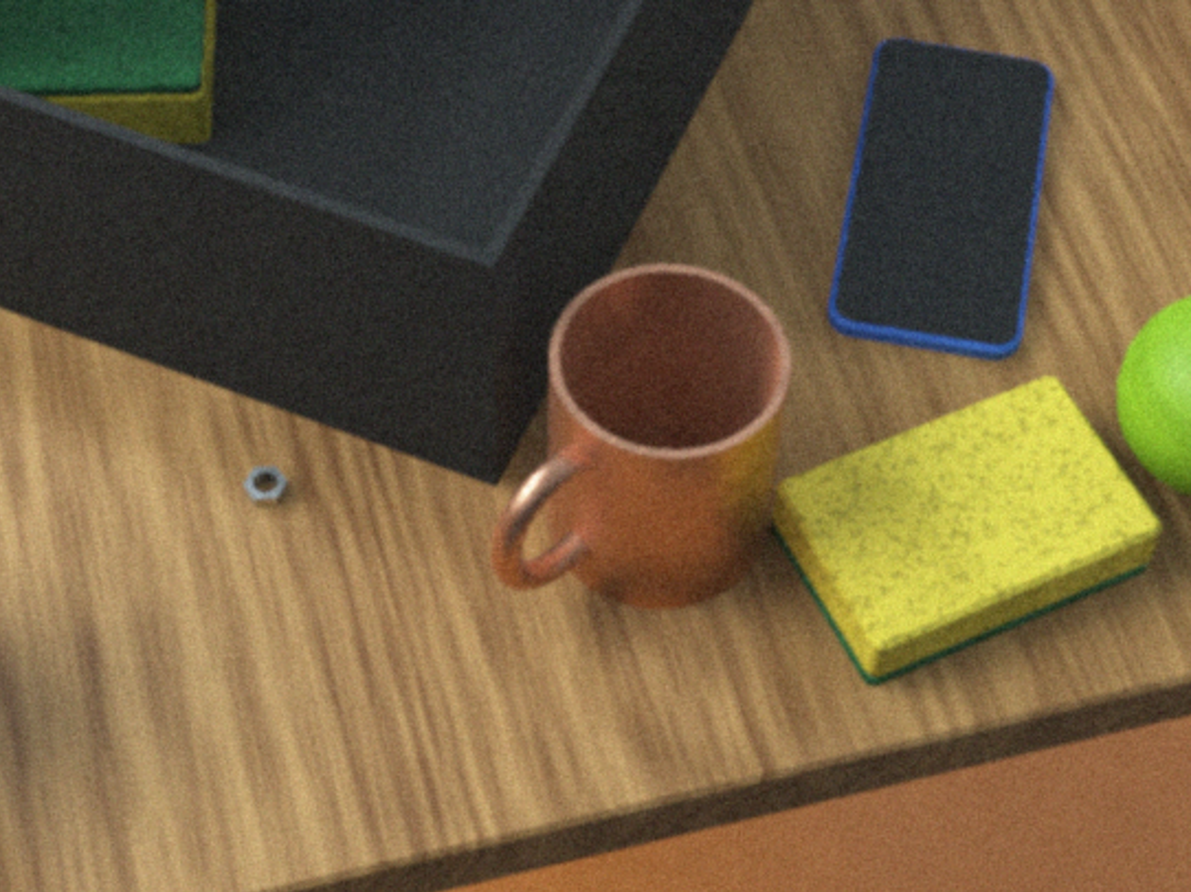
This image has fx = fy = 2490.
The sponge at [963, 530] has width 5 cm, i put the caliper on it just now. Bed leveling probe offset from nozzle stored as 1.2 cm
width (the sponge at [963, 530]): 5 cm
